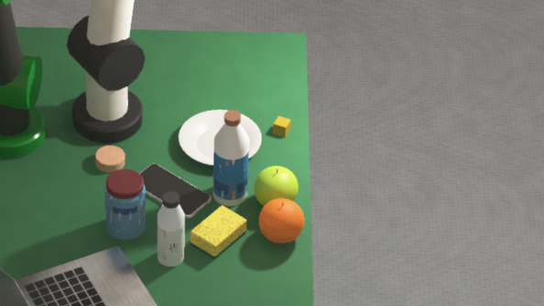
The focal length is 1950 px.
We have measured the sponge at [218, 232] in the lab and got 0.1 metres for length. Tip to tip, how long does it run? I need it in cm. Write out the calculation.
Actual span ≈ 10.0 cm (from the question)
So the length is 10.0 cm.
